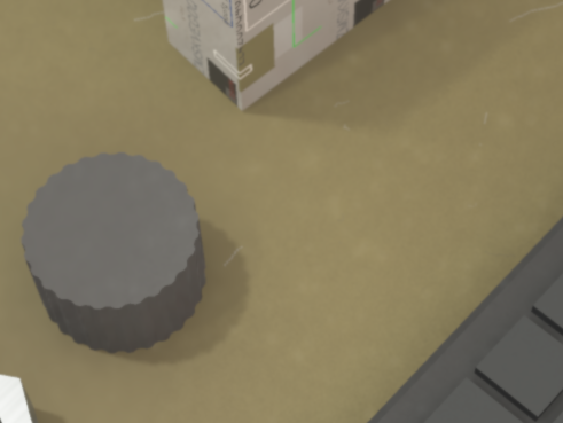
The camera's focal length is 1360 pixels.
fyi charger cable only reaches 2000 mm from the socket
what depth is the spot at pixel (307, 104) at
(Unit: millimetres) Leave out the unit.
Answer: 332
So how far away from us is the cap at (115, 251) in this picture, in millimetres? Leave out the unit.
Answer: 287
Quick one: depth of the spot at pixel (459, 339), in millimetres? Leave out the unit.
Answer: 286
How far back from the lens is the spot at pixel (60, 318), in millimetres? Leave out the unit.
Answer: 295
